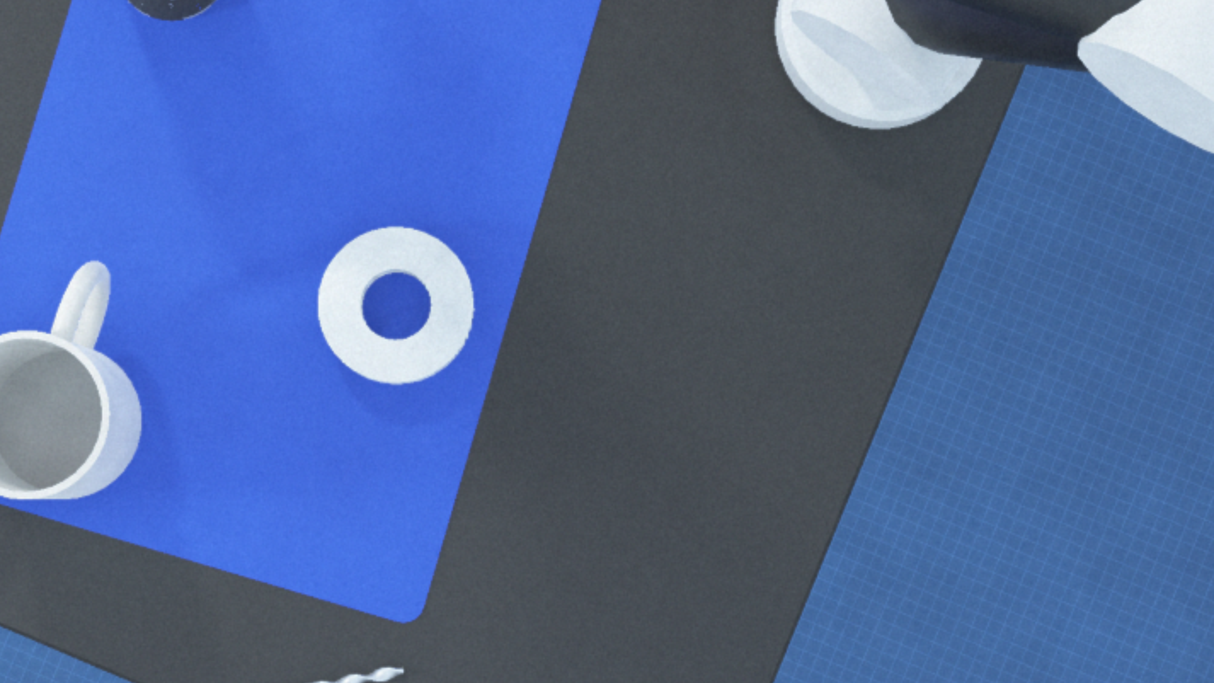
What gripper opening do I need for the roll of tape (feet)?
Approximately 0.2 feet.

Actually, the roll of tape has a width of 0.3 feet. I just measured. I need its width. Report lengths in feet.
0.3 feet.

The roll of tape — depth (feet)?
Approximately 5.6 feet.

